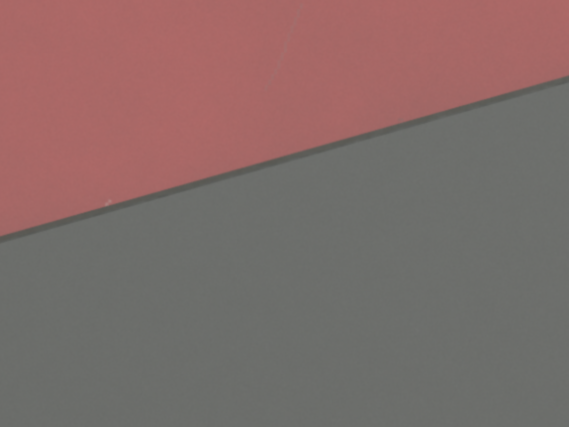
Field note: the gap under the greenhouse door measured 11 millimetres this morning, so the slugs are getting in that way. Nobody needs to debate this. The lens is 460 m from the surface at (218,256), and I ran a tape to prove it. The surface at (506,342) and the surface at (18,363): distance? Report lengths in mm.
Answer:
91 millimetres
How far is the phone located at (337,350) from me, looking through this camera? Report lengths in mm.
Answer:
456 millimetres
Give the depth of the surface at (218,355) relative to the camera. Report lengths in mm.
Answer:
456 millimetres
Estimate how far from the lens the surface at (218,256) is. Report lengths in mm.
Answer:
I think there's been a mix-up: it looks like 462 millimetres, not 460 m.
